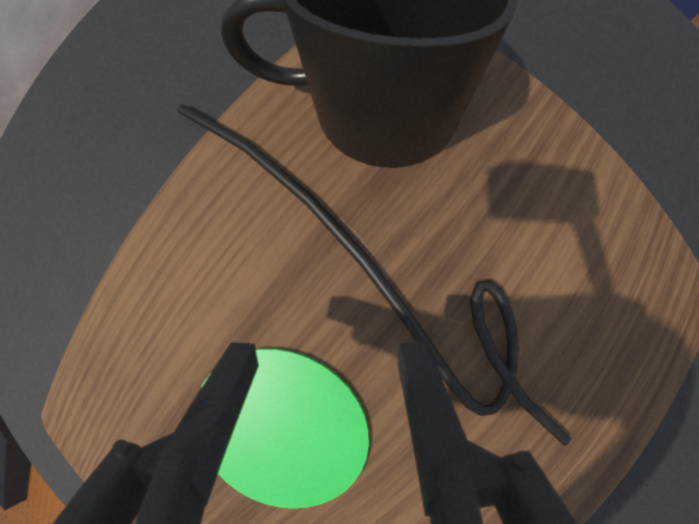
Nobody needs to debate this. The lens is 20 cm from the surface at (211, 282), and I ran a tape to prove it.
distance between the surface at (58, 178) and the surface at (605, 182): 48 cm
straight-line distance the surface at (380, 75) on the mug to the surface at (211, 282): 16 cm
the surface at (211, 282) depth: 20 cm
